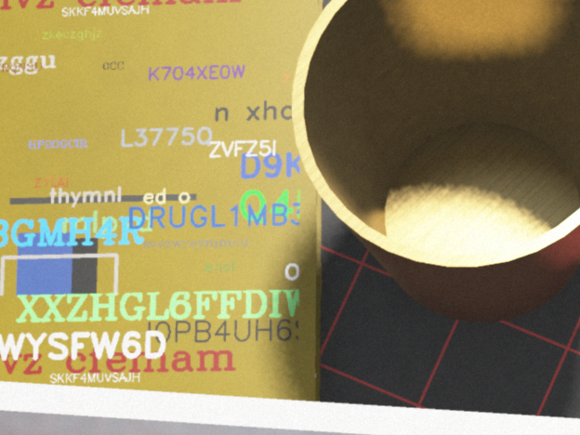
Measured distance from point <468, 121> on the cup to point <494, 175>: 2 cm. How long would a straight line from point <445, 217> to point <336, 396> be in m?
0.068
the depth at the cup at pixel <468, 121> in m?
0.968
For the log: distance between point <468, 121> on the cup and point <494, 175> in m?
0.02
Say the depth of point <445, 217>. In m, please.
0.961
